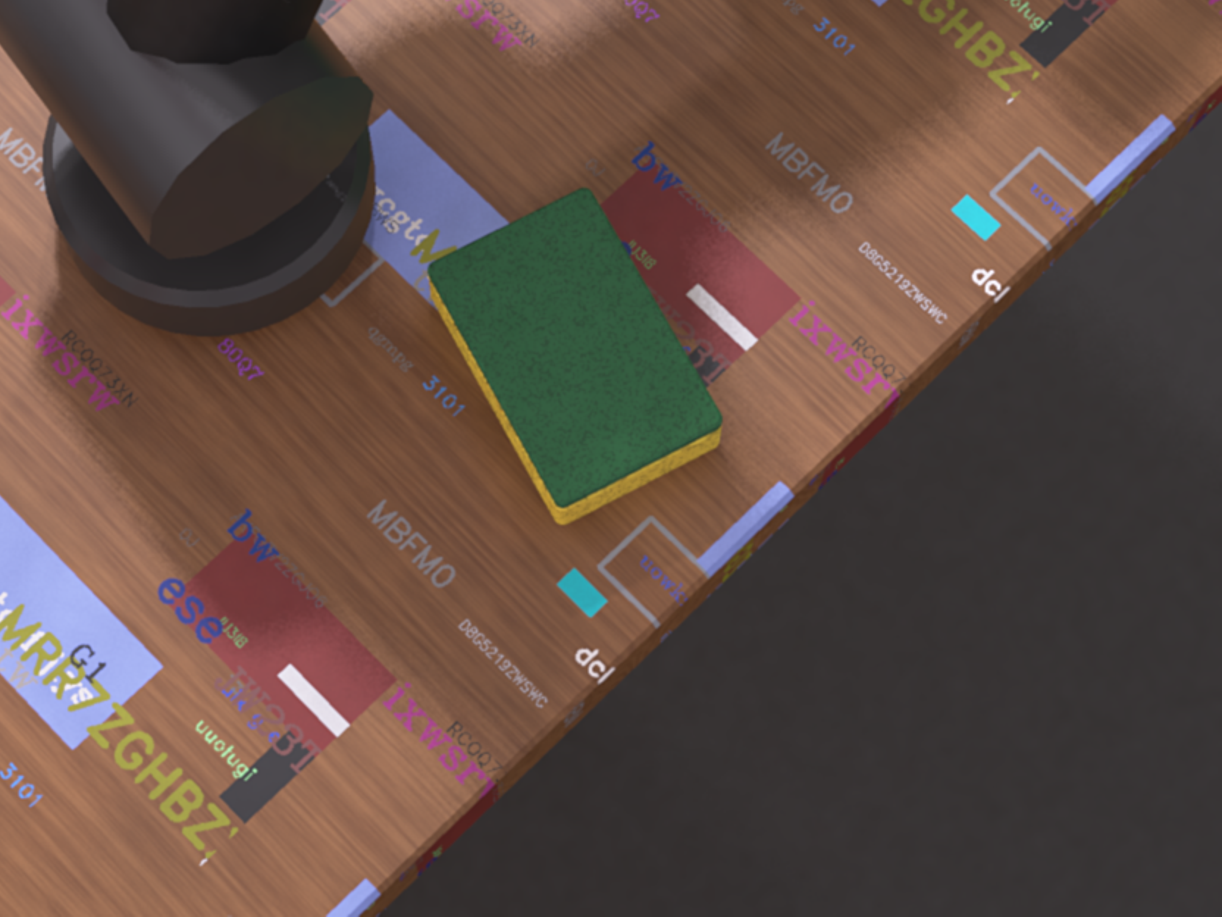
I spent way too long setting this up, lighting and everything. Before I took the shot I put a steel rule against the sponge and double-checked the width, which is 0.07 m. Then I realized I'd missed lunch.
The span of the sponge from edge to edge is 0.07 m.
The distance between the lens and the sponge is 1.08 m.
